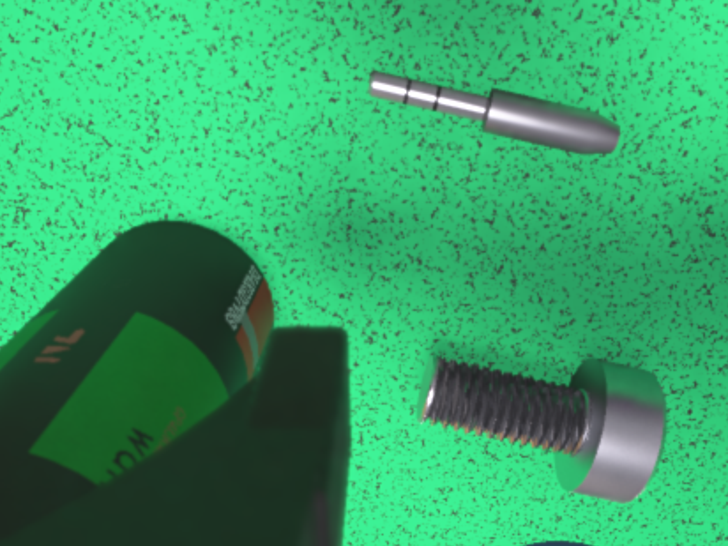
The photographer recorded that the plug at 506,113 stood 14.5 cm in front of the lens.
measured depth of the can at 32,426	9.6 cm
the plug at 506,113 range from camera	14.5 cm
